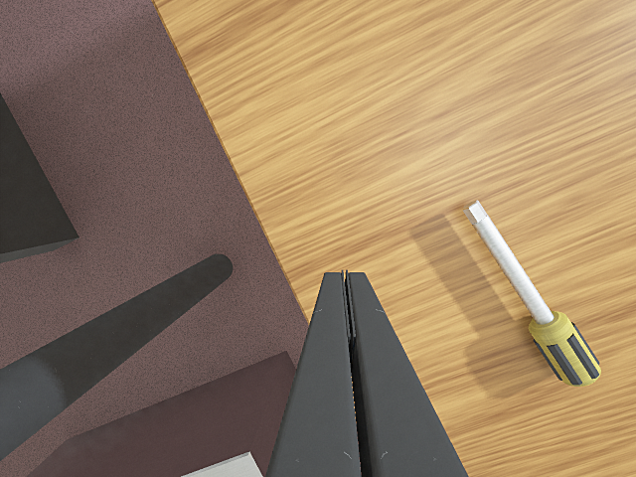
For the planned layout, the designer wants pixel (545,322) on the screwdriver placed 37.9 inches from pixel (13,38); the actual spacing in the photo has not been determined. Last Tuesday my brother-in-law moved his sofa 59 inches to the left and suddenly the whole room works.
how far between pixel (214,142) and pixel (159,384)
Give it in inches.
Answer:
32.7 inches
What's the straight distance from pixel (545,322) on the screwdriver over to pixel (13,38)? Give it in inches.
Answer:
59.5 inches
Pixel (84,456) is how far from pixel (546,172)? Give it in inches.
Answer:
54.2 inches
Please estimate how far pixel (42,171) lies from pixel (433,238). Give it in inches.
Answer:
52.1 inches
